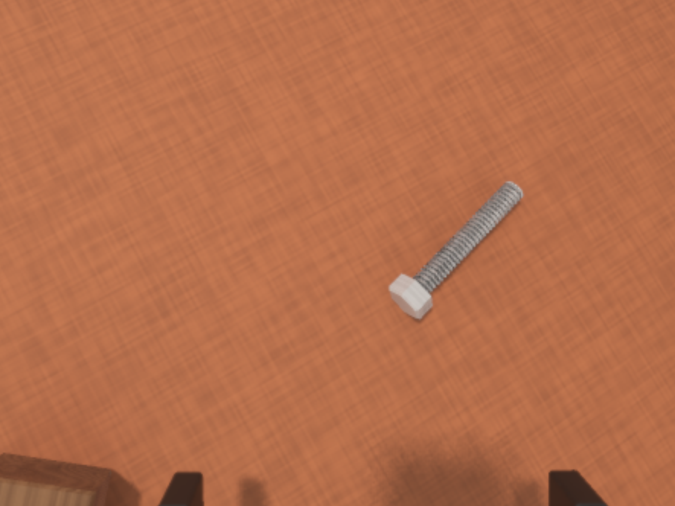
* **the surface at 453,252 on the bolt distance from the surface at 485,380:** 44 mm
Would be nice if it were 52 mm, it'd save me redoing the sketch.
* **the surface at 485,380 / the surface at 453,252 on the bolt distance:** 44 mm
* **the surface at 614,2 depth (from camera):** 254 mm
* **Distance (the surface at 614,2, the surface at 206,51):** 158 mm
